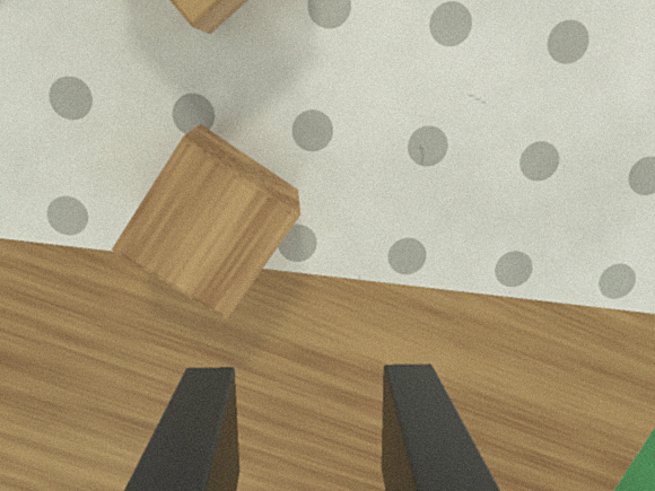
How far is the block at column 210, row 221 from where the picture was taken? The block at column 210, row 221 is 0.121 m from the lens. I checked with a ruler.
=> 0.121 m
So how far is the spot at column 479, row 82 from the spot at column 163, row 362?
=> 0.106 m
